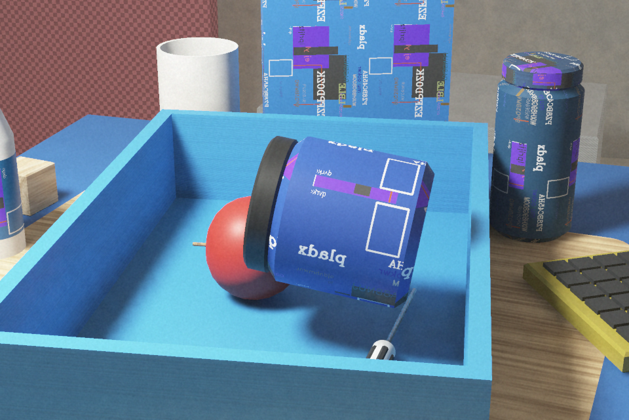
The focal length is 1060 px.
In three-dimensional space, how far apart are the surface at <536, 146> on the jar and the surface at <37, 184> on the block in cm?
Around 38.9cm, point to point.
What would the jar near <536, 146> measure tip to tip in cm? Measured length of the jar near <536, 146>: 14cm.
It's 14cm, as stated.
